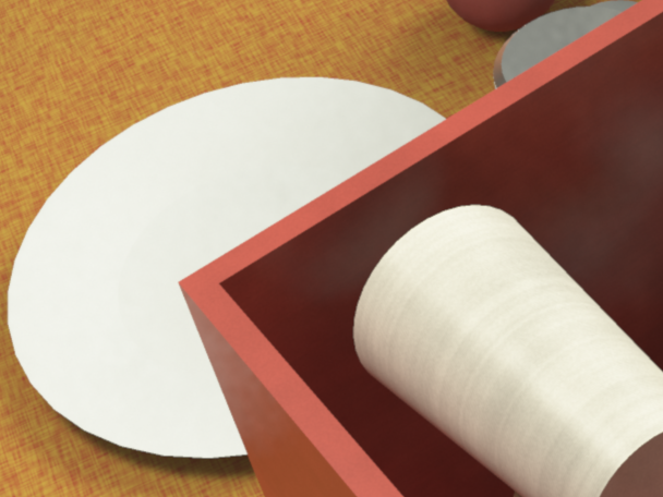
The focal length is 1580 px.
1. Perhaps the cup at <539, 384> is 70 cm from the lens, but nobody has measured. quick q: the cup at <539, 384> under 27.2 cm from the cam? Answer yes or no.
no
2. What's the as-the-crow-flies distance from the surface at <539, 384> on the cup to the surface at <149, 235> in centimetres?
40.7
